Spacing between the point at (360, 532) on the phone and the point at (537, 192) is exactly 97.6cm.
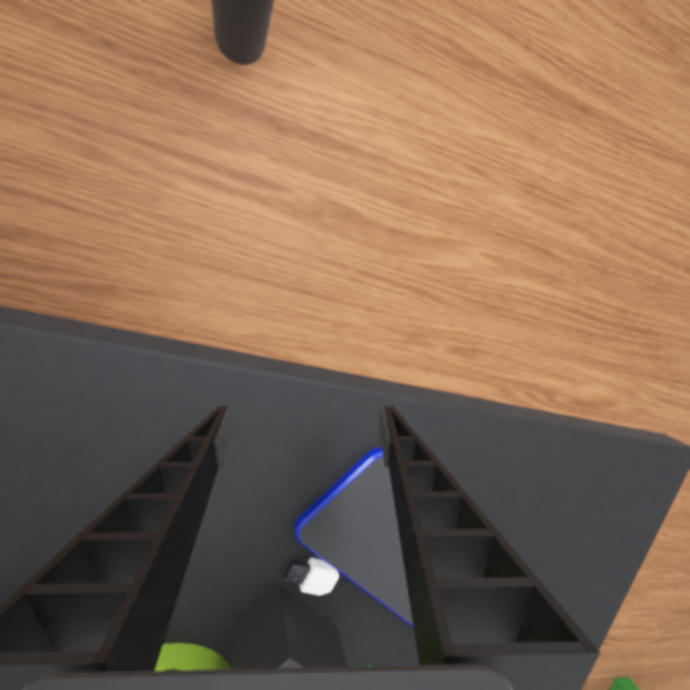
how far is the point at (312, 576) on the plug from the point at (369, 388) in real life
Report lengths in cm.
I get 11.6cm.
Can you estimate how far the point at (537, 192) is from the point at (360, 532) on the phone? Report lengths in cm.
I get 97.6cm.
